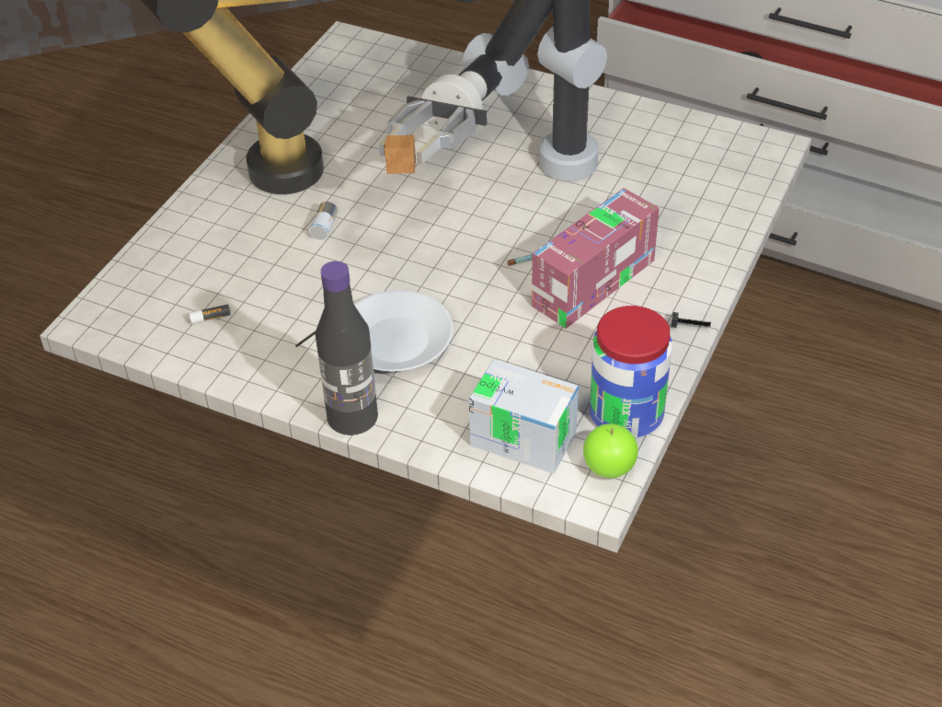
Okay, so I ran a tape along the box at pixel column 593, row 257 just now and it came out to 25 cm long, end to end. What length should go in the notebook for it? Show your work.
True span: about 25.0 cm (from the question)
So the length is 25.0 cm.
